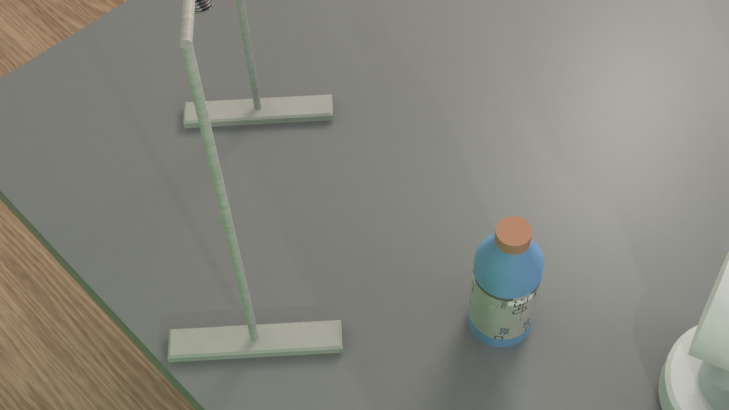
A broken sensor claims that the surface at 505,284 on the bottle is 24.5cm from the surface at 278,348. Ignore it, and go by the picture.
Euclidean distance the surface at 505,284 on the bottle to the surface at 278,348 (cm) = 22.2
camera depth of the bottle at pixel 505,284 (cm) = 88.3
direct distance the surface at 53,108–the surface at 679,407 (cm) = 71.7
